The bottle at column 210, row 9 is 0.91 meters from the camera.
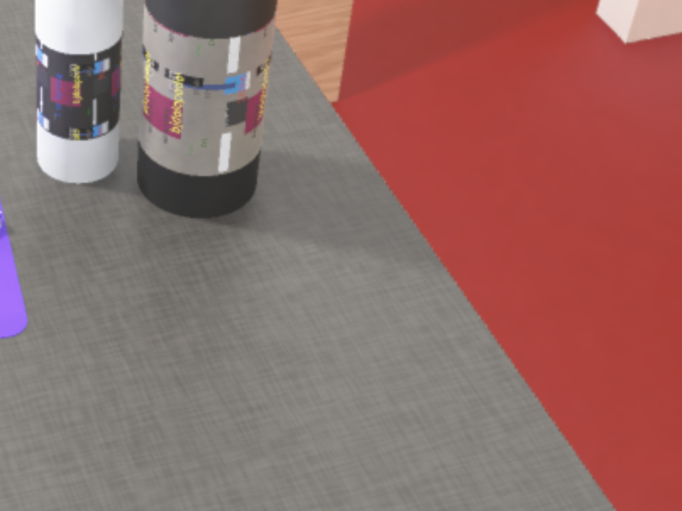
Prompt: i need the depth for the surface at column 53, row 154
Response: 1.025 meters

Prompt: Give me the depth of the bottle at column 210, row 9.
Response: 0.91 meters

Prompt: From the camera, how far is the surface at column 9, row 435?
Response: 0.868 meters

